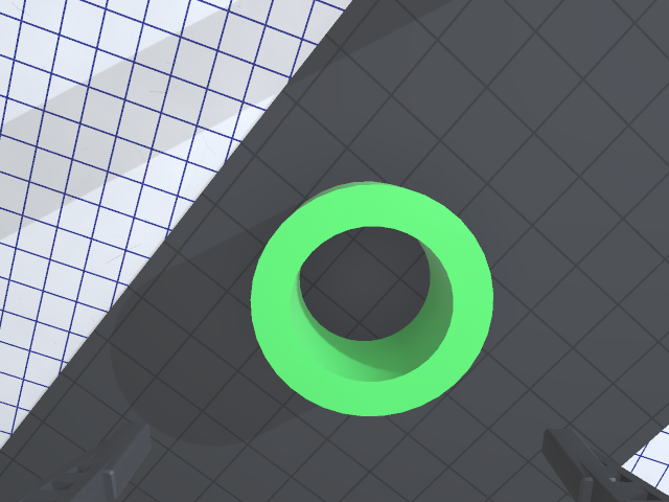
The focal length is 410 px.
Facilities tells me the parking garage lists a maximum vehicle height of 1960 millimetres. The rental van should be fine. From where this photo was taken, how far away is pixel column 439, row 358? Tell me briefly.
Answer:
About 195 millimetres from the camera.
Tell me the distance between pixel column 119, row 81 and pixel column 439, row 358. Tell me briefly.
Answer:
Roughly 219 millimetres.
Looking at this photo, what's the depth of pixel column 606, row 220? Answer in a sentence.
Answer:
Pixel column 606, row 220 sits about 230 millimetres away.
